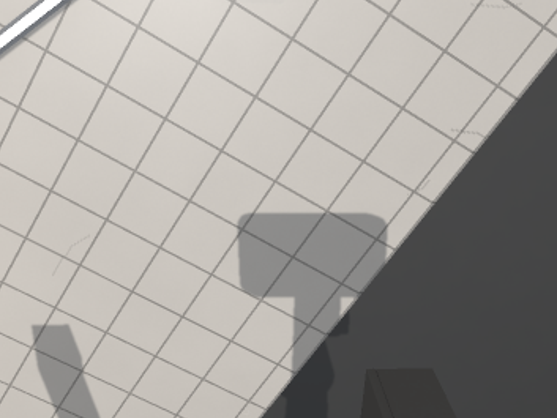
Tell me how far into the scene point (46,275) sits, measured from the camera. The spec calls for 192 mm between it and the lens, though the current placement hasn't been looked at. About 214 mm.
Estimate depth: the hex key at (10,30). Depth: 177 mm.
